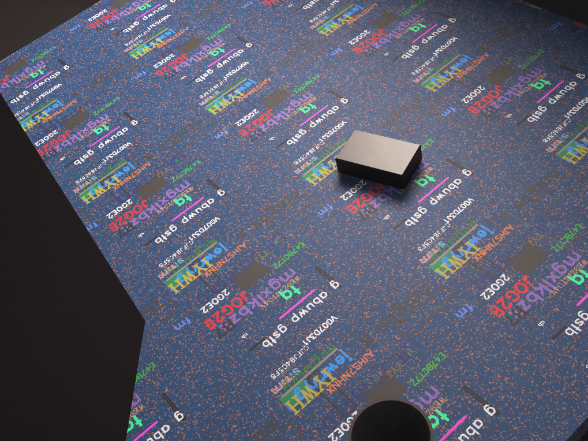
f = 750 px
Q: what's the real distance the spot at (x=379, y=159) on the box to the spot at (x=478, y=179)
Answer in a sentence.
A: The distance is about 12.8 cm.
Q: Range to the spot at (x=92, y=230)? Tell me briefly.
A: Roughly 103.2 cm.
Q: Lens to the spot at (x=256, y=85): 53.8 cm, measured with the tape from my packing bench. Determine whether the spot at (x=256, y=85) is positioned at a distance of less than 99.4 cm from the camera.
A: Yes
